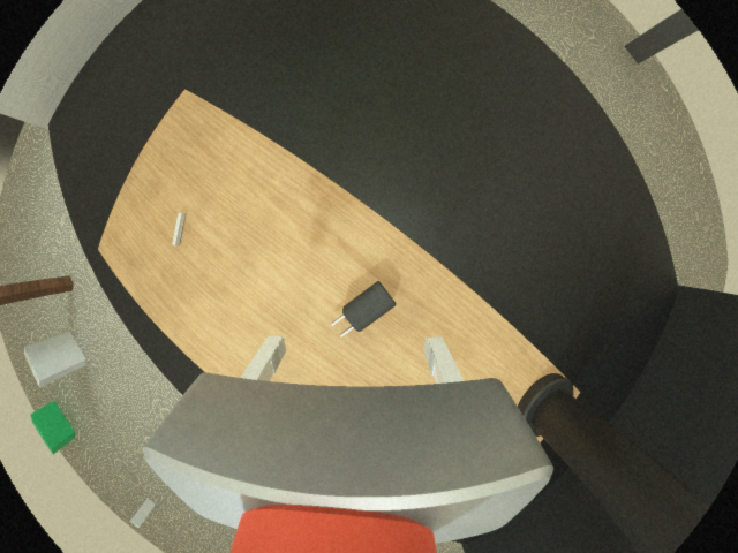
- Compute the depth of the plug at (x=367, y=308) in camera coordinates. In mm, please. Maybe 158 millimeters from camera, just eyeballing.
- 206 millimeters.
